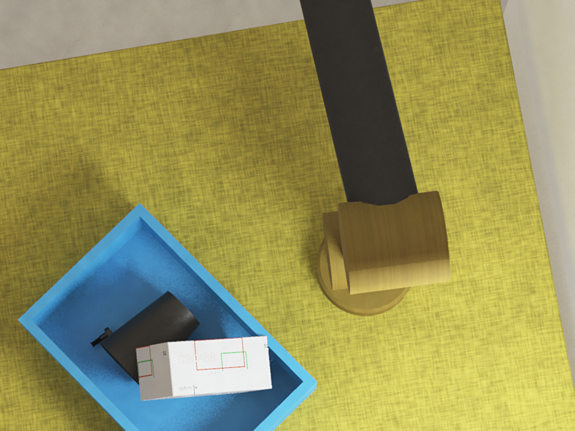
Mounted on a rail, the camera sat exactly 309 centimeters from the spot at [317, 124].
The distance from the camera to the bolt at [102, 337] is 303 centimeters.
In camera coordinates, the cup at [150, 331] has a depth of 297 centimeters.
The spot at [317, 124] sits 309 centimeters from the camera.
